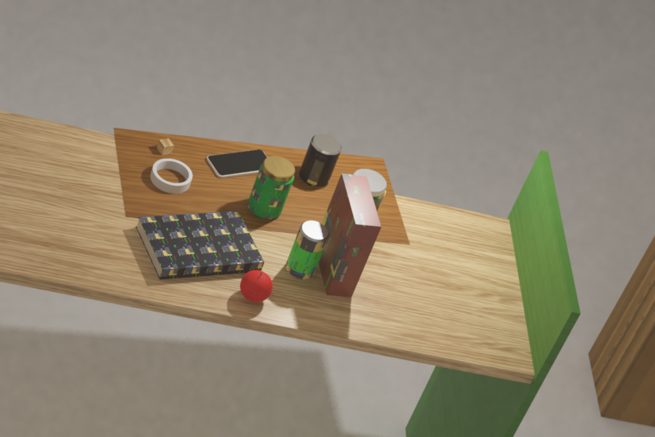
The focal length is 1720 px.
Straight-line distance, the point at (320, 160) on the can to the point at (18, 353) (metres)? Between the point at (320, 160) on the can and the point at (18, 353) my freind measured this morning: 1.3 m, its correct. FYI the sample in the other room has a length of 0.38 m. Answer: 1.3
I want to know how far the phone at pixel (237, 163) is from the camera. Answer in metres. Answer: 5.01
